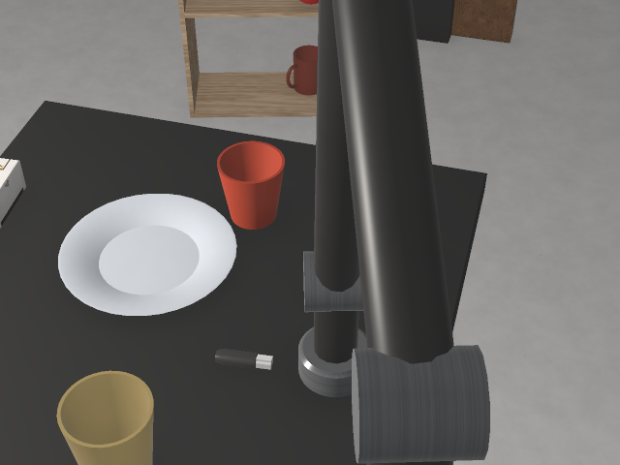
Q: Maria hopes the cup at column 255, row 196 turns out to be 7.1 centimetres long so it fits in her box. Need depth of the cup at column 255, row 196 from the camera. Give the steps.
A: Real span ~ 9.6 cm
Edges: (250, 141), (250, 229)
Apparent span = 229 - 141 = 88 px
Focal length ~ 1010 px
Distance from the camera = focal length * real span / apparent span = 1010 * 9.6 / 88 = 110.2 cm
